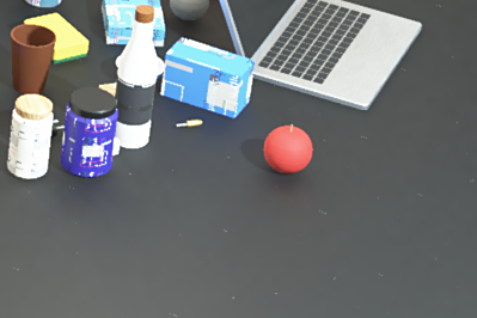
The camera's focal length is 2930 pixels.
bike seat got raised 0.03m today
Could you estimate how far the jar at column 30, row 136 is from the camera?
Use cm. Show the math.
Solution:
Real size: about 13.0 cm
Opposite edges: (25, 178), (35, 94)
Size in the image = sqrt((35 - 25)^2 + (178 - 94)^2) = 85 px
Depth = focal length * real size / size in the image = 2930 * 13.0 / 85 = 448.1 cm
